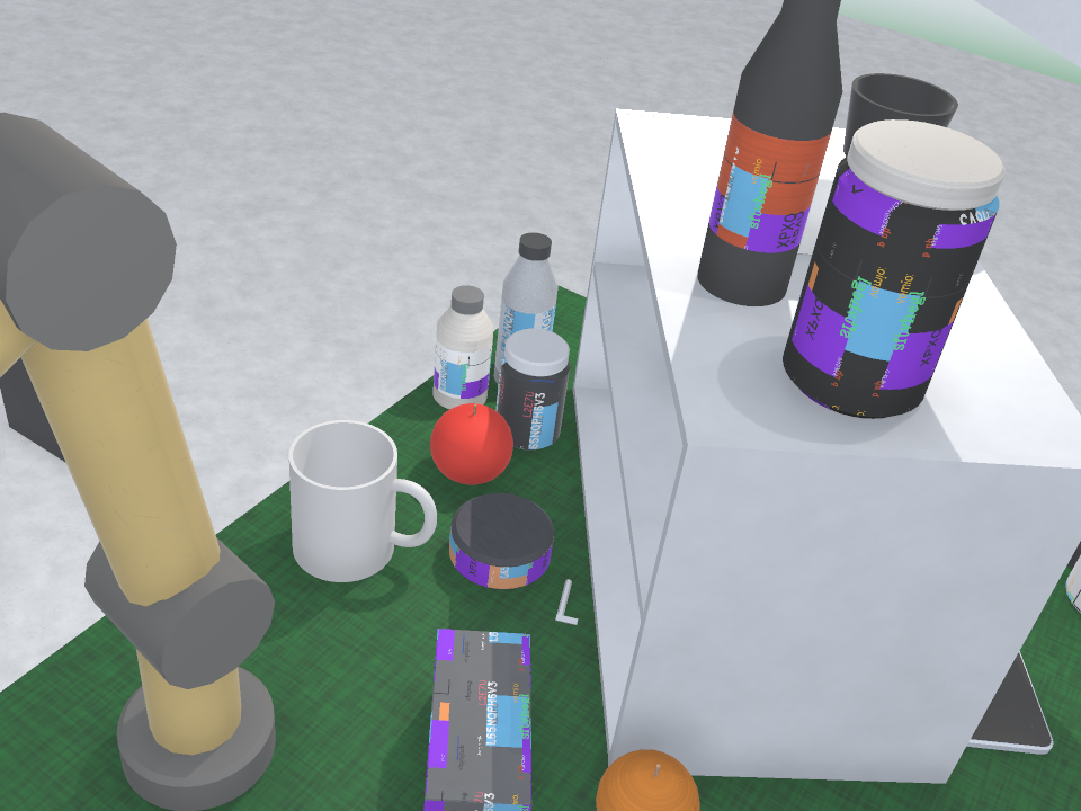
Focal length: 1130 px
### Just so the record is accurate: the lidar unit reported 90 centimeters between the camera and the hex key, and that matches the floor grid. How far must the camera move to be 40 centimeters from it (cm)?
50 centimeters

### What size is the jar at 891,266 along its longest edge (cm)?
16.2 centimeters

